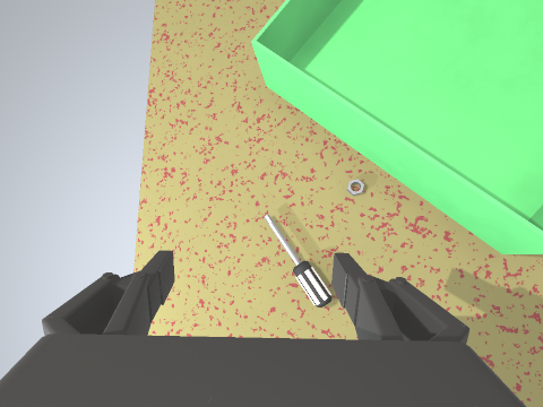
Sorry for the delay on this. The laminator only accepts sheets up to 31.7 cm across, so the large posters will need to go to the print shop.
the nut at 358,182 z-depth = 35 cm
